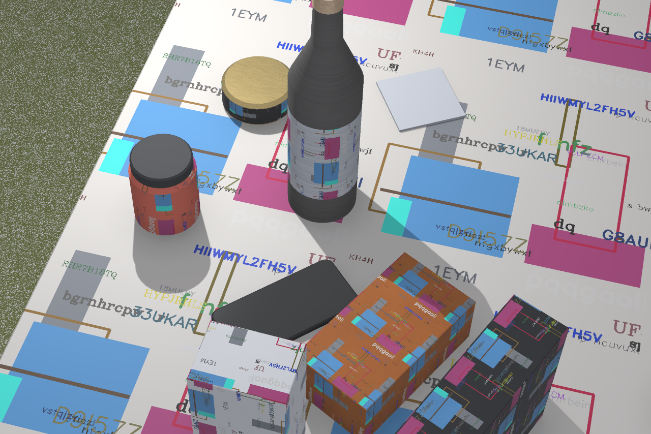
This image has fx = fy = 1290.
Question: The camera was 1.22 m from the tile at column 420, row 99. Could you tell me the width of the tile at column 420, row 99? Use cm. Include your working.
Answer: Depth = 122.0 cm, as given
Edges: (387, 106), (452, 91)
Apparent span = sqrt((452 - 387)**2 + (106 - 91)**2) = 67 px
Actual span = depth * apparent span / focal length = 122.0 * 67 / 1290 = 6.3 cm
